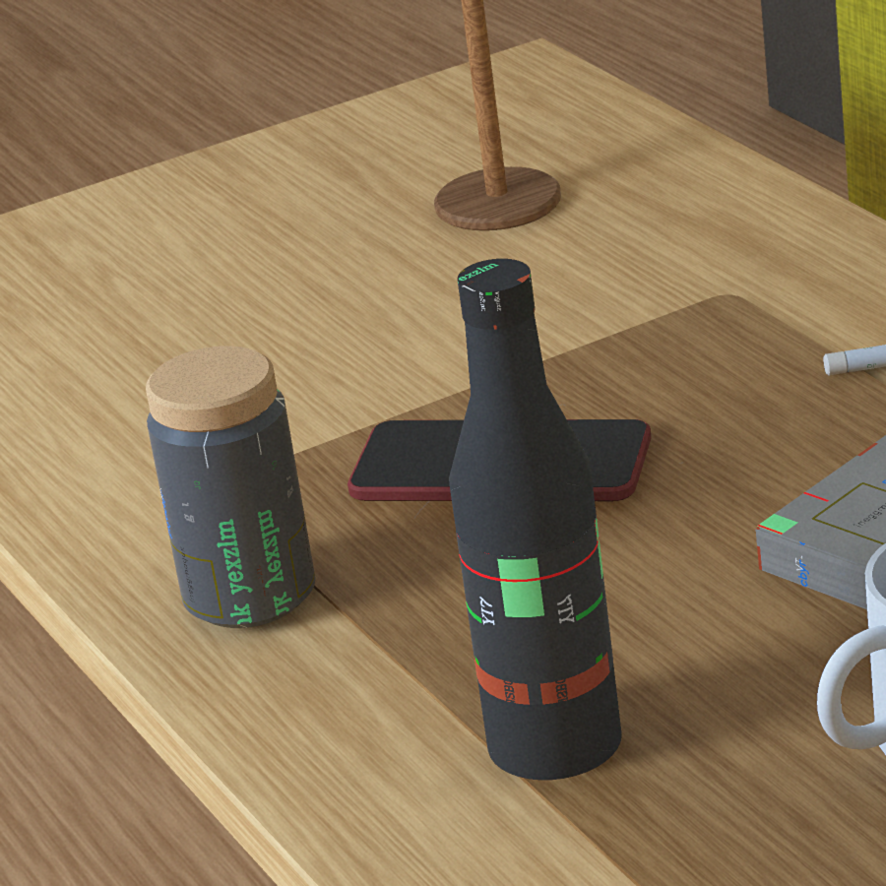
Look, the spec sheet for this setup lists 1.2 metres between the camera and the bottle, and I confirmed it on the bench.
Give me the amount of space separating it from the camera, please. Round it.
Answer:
1.2 metres.
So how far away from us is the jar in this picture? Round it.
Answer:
1.3 metres.
